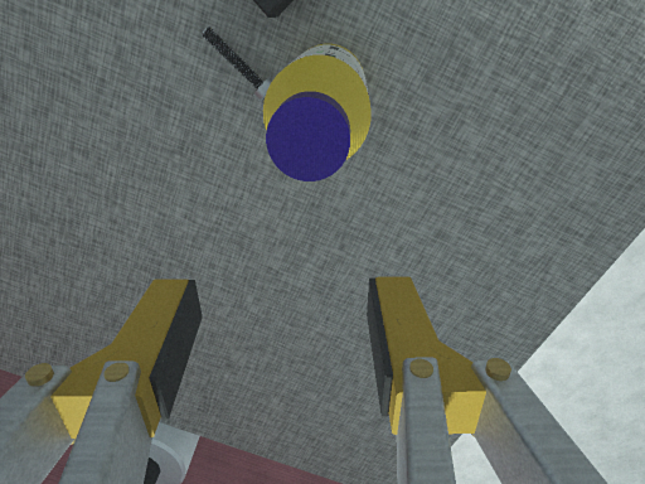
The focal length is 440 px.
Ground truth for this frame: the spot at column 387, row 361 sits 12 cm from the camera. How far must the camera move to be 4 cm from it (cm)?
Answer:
8 cm
